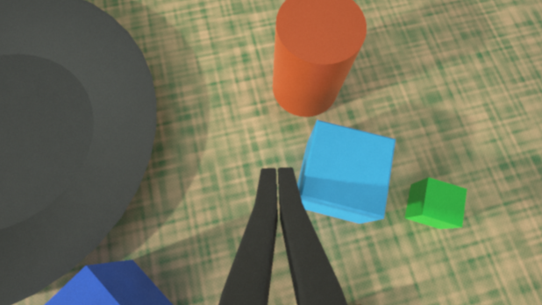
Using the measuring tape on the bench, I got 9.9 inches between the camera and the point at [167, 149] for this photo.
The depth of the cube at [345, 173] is 7.7 inches.
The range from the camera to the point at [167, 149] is 9.9 inches.
